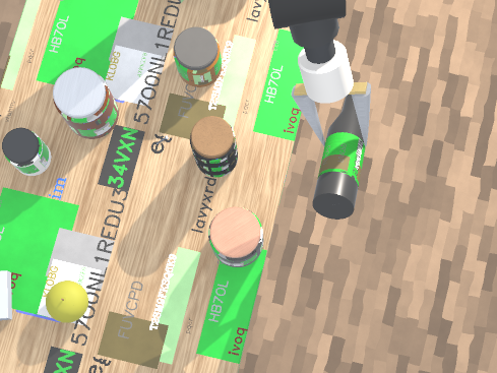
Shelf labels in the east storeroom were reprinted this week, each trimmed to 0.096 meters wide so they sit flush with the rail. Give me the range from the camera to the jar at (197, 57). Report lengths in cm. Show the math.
True size ≈ 7.4 cm
Edges: (175, 62), (219, 51)
Size in the image = sqrt((219 - 175)^2 + (62 - 51)^2) = 45 px
Focal length ≈ 1020 px
Distance from the camera = focal length * true size / size in the image = 1020 * 7.4 / 45 = 167.7 cm
